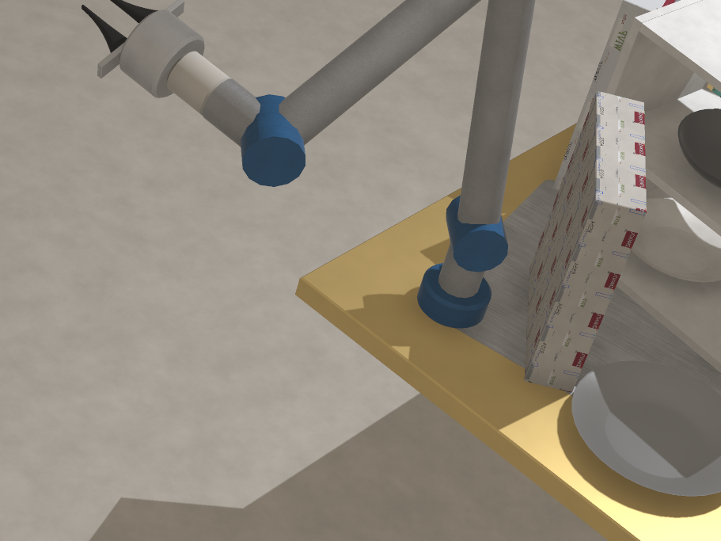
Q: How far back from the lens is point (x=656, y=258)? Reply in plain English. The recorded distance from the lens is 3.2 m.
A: According to the information above, 3.2 m.
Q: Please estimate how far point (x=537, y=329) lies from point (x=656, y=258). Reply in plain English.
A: 0.34 m
